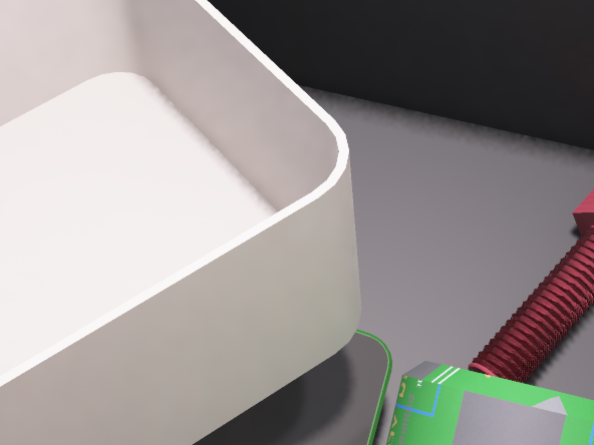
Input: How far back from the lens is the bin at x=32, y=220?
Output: Maybe 49 cm.
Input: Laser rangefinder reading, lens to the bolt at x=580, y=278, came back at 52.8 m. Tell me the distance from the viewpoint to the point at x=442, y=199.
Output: Roughly 56.5 cm from the viewpoint.
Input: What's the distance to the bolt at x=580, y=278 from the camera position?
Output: It looks closer to 52.8 cm, so I'd double-check that 52.8 m.
